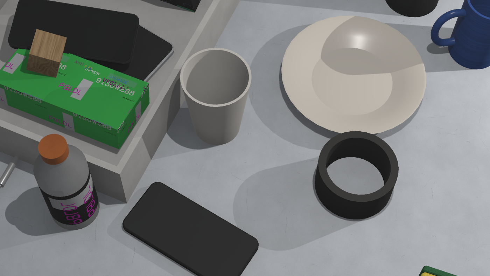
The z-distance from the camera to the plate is 109.8 centimeters.
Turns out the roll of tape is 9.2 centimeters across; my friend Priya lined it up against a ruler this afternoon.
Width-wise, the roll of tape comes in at 9.2 centimeters.
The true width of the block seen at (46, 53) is 3.7 centimeters.
